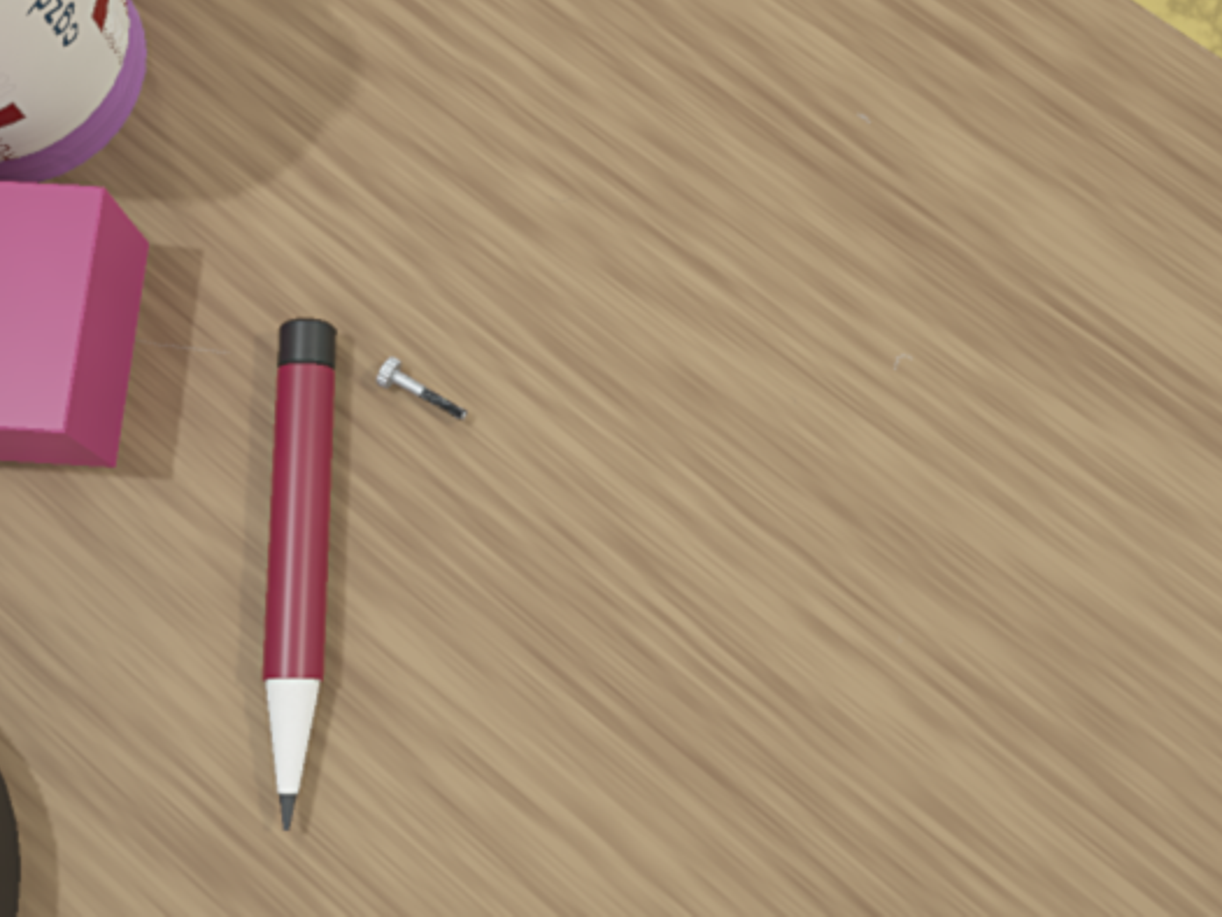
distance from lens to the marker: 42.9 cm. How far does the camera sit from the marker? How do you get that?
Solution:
Distance: about 42.9 cm (given)
No estimate is needed, so the answer is 42.9 cm.
